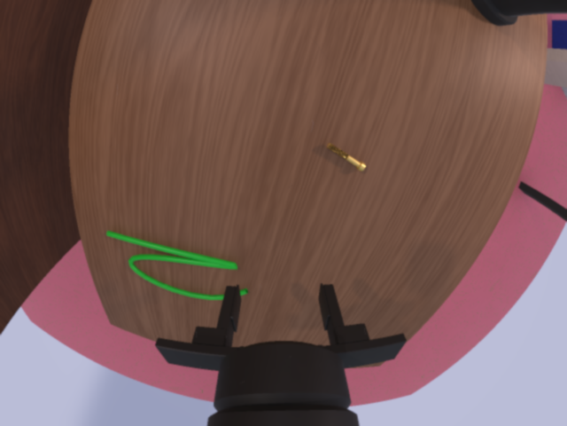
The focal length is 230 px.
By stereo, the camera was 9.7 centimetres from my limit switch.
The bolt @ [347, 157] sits 17.3 centimetres from the camera.
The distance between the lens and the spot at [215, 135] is 16.7 centimetres.
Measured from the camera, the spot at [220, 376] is 7.4 centimetres away.
